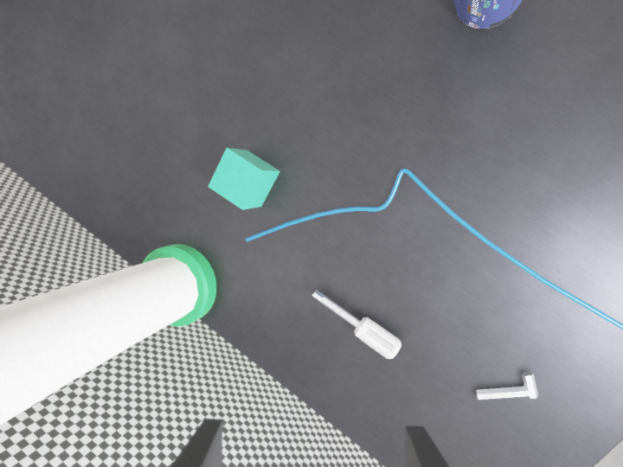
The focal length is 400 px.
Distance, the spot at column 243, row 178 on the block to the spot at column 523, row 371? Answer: About 30.6 cm.
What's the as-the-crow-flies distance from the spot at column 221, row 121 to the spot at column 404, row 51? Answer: About 19 cm.
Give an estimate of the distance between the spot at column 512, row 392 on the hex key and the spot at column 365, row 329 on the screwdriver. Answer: About 13.9 cm.
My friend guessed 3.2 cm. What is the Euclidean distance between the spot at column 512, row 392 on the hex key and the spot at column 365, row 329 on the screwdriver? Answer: About 13.9 cm.
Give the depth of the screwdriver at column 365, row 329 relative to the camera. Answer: About 37.8 cm.
